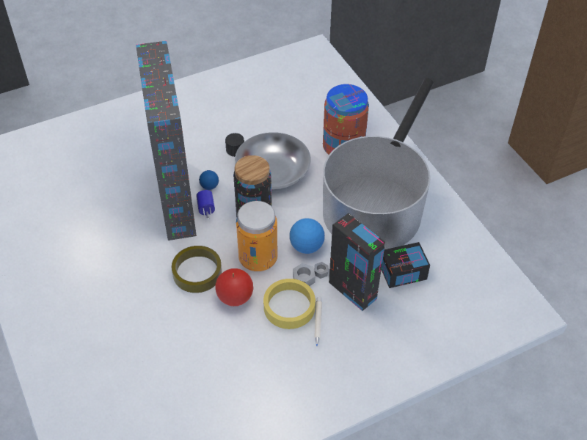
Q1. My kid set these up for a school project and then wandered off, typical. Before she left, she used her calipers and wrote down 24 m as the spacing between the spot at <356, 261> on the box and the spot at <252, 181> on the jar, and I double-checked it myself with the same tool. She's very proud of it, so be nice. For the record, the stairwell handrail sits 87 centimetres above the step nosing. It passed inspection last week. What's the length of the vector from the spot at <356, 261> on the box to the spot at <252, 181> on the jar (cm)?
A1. I think there's been a mix-up: it looks like 24 centimetres, not 24 m.

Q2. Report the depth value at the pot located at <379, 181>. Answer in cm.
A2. about 169 centimetres

